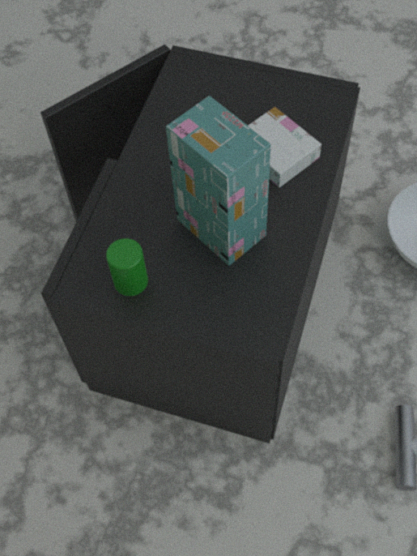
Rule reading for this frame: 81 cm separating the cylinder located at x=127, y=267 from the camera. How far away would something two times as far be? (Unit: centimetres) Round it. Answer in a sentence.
That comes to 162 cm.
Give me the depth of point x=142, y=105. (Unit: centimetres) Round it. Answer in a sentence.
It's 111 cm away.
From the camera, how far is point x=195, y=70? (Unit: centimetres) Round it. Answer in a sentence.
The camera is 104 cm from point x=195, y=70.
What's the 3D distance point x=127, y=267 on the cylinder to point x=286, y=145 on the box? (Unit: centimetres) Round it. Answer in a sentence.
I get 27 cm.
